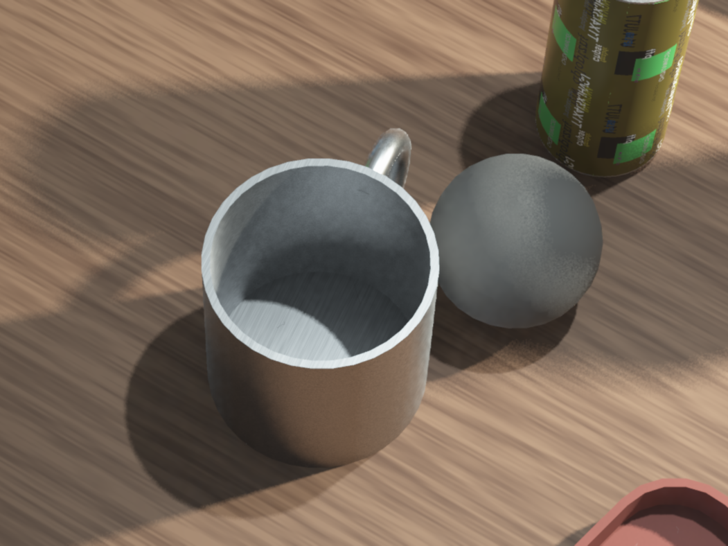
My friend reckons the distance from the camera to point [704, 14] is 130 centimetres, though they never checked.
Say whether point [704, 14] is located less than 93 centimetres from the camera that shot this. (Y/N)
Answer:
N.
